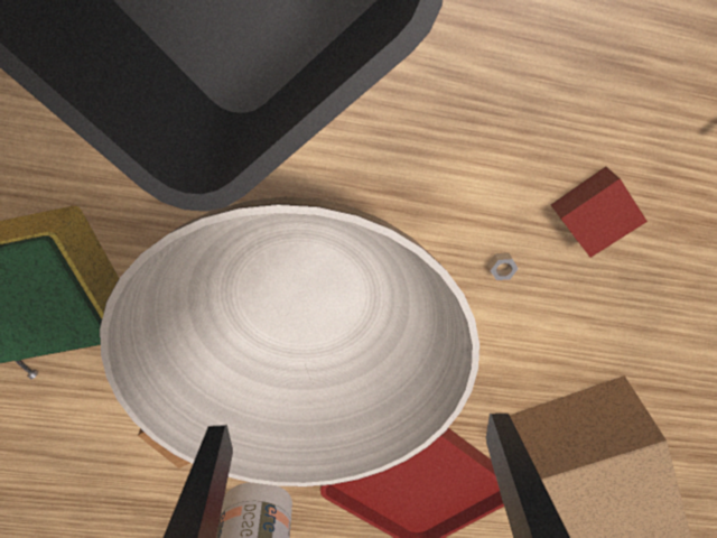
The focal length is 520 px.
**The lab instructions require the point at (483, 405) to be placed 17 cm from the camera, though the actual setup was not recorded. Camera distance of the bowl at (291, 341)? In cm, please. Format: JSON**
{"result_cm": 29.9}

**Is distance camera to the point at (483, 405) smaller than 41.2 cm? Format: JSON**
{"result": true}

